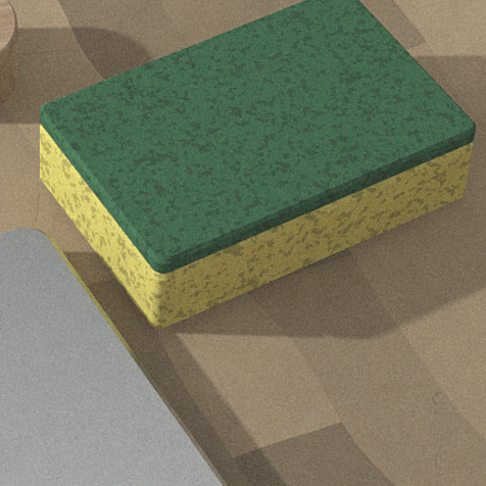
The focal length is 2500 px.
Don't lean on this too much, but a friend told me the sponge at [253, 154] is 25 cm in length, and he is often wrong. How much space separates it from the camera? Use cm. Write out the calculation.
Actual size: about 11.0 cm
Endpoints: (77, 227), (428, 74)
Size in pixels = sqrt((428 - 77)^2 + (227 - 74)^2) = 383 px
Depth = focal length * actual size / size in pixels = 2500 * 11.0 / 383 = 71.8 cm
